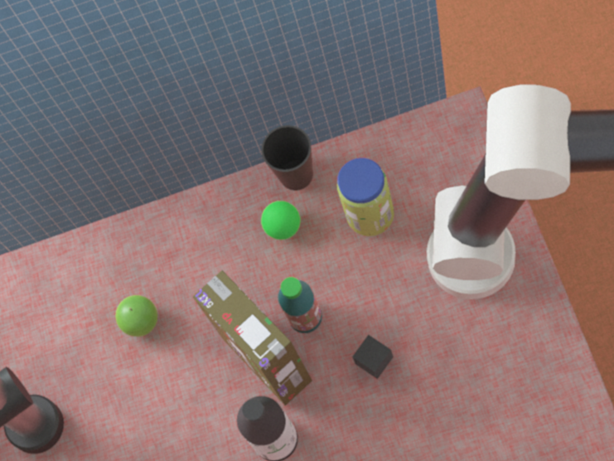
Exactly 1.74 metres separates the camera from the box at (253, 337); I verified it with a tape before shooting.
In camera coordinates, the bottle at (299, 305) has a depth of 1.84 metres.
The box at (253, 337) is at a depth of 1.74 metres.
